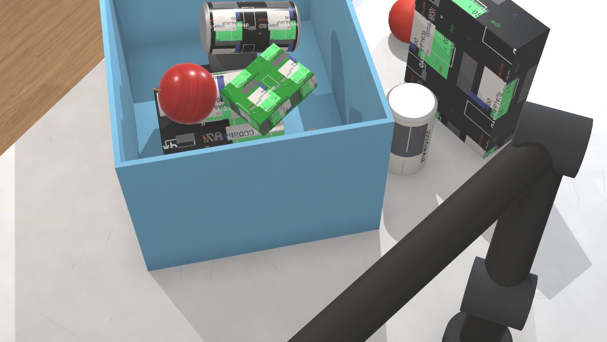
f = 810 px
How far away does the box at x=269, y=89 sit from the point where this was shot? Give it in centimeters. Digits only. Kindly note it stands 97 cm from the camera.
97
